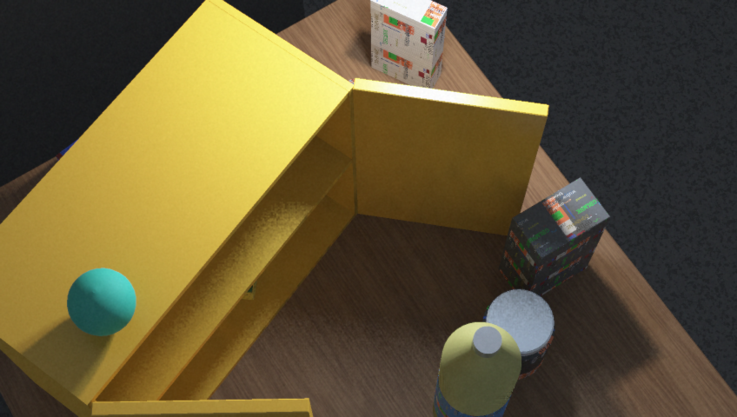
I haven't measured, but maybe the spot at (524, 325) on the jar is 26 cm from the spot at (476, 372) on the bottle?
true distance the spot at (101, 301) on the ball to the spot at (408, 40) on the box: 63.6 cm
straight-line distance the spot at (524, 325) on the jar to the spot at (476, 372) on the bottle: 19.4 cm
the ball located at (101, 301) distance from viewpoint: 115 cm
